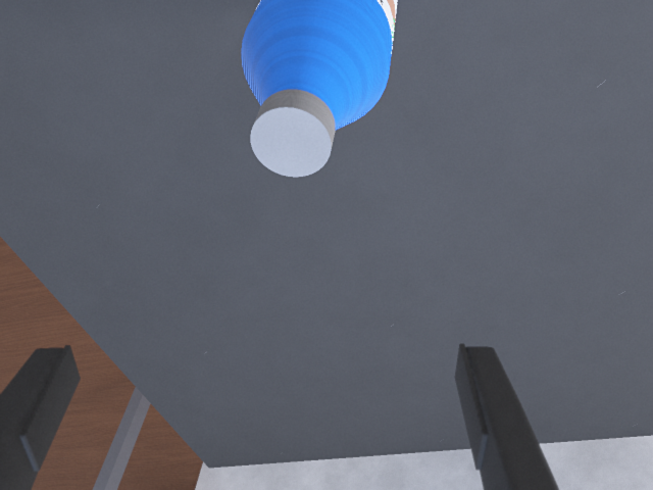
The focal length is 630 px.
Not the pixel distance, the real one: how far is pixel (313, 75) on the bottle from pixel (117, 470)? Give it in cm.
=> 173.2 cm
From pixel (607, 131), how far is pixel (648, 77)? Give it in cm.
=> 4.4 cm
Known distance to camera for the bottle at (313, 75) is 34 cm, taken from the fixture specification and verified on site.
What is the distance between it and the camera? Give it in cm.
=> 34 cm
